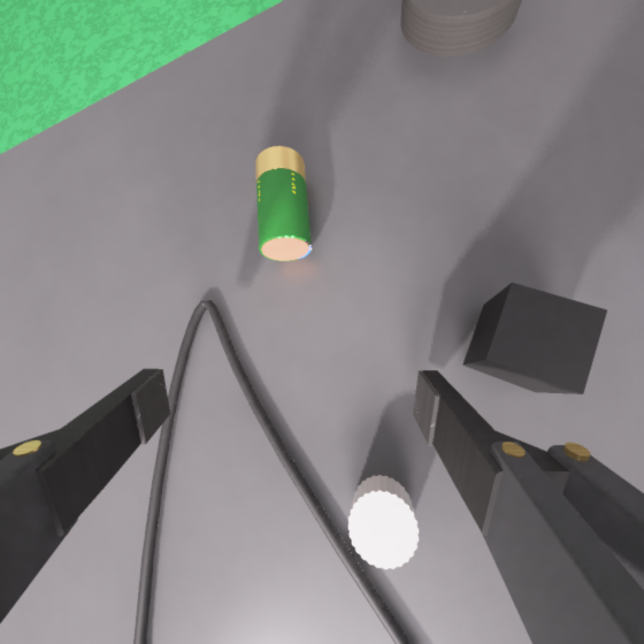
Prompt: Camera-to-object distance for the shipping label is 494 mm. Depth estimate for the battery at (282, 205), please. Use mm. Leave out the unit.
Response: 136

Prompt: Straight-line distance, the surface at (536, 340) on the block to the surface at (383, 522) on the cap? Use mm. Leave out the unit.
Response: 84

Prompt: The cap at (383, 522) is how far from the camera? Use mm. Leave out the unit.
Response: 105

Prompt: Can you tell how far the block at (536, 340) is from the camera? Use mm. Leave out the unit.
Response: 99

